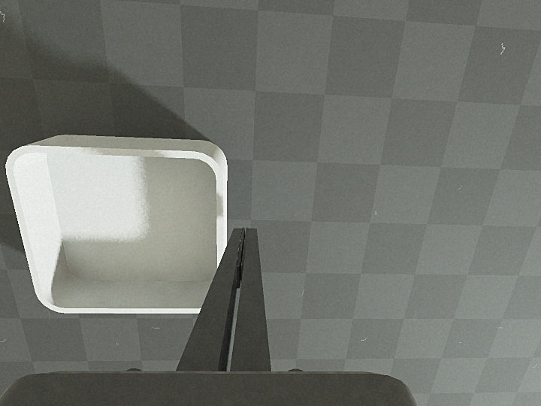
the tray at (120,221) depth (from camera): 21 cm
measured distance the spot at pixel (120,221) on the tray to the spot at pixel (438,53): 21.7 cm
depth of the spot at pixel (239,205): 21.4 cm
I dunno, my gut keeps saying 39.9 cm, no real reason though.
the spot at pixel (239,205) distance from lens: 21.4 cm
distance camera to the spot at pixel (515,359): 28 cm
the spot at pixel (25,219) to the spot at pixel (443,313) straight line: 29 cm
